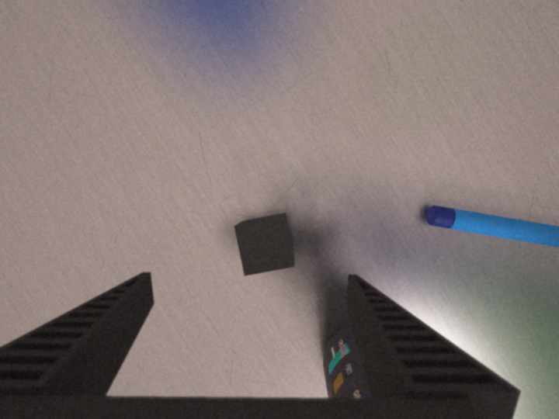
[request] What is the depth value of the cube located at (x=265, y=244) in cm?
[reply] 19.3
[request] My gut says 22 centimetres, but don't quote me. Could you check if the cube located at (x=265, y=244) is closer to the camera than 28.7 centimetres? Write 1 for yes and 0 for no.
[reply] 1
